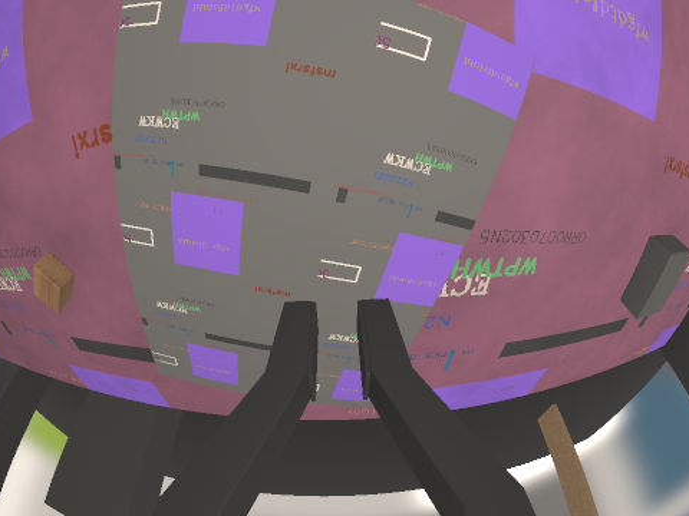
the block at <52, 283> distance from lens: 4.9 inches
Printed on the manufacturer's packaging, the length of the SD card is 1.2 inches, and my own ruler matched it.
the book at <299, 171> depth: 4.2 inches
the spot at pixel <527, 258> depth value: 5.9 inches
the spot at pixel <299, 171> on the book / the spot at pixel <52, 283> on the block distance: 6.8 inches
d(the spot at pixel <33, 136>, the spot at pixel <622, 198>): 13.6 inches
